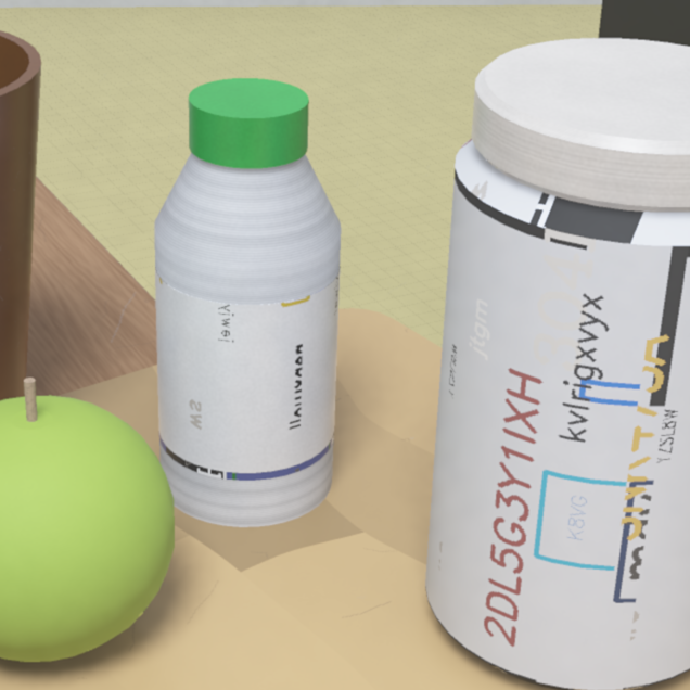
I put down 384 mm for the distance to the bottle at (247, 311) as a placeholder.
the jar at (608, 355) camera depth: 328 mm.
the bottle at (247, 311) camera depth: 402 mm.
